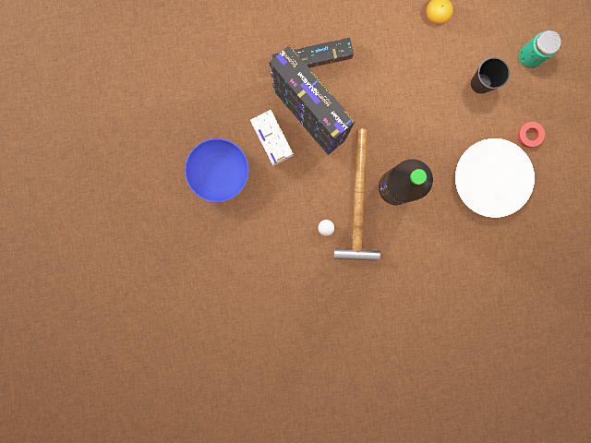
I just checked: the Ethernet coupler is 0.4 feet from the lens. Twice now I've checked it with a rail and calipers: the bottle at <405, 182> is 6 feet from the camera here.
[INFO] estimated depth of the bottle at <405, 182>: 6 feet.
